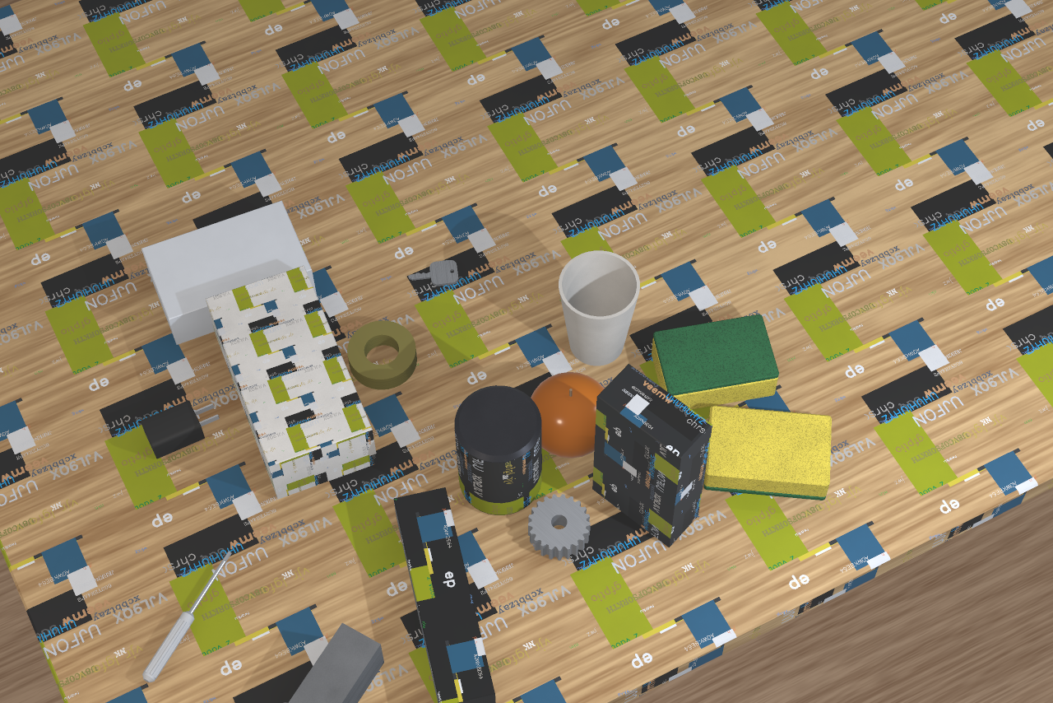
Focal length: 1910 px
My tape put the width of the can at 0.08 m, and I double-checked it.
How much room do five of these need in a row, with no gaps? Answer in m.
It works out to 0.4 m.
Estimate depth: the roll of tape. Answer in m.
It's 1.95 m away.
